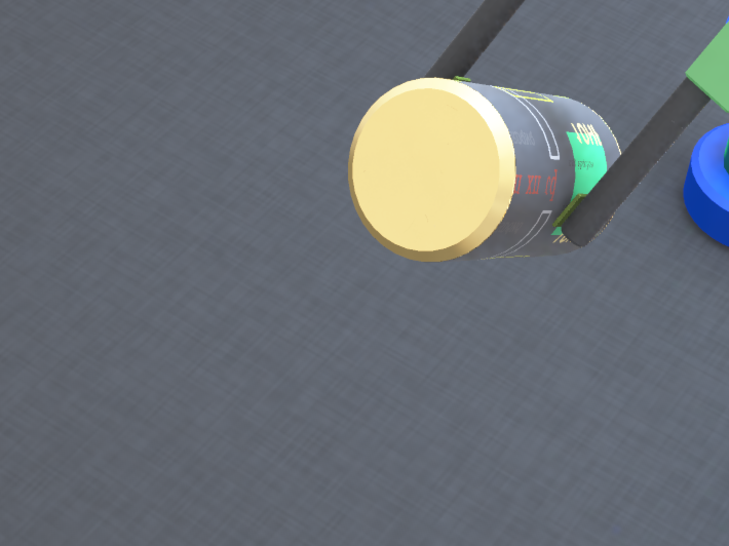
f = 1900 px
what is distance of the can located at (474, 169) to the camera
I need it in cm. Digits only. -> 66.7
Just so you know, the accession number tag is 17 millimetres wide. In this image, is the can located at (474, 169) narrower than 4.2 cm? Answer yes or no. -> No.
